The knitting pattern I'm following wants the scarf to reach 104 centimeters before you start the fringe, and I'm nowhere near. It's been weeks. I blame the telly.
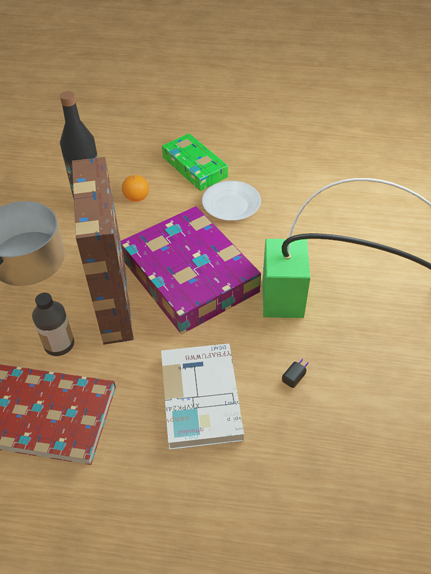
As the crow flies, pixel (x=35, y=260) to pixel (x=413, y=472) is 84.5 centimeters.
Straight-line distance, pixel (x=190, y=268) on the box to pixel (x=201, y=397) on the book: 28.6 centimeters.
